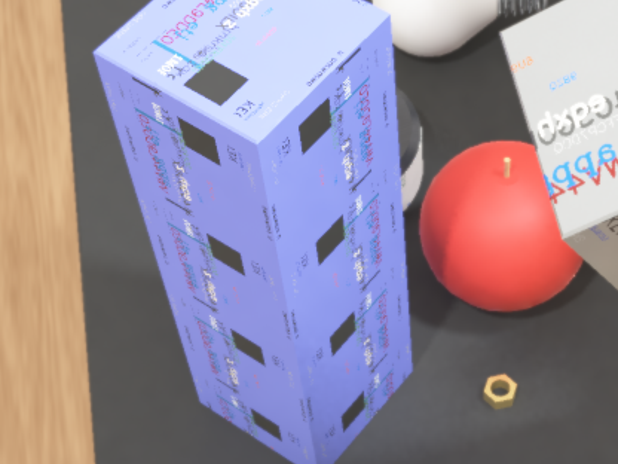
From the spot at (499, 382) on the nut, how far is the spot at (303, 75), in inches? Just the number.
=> 8.7
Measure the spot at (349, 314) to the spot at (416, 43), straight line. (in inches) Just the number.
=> 8.6
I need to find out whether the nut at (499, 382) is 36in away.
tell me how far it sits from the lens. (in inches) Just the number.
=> 24.4
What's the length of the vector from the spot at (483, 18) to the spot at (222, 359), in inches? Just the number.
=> 9.7
